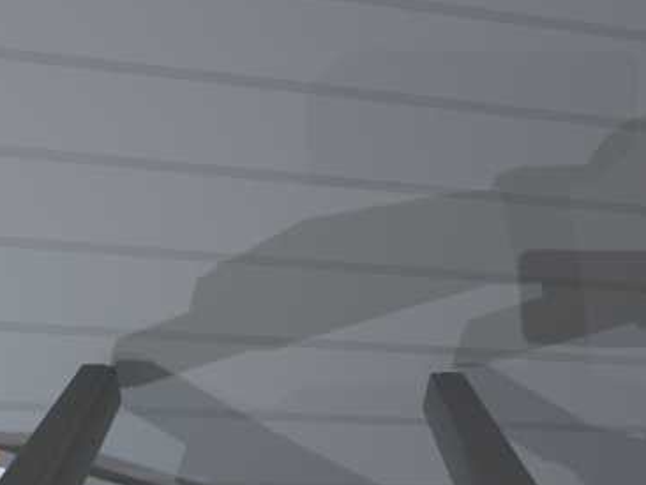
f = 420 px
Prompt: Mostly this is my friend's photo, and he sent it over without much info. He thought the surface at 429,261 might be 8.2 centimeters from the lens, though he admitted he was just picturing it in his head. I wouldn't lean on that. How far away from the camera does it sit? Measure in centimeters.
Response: 11.5

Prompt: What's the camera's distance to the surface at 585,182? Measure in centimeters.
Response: 12.2

